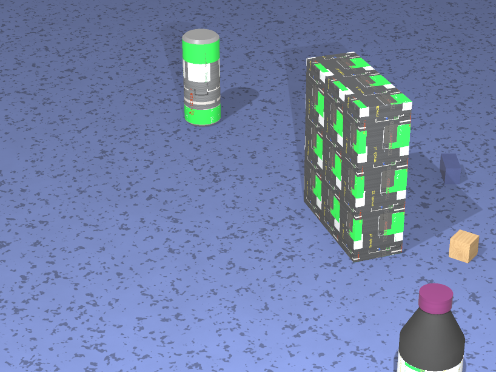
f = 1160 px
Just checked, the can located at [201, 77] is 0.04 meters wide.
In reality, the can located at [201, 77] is 0.04 meters wide.
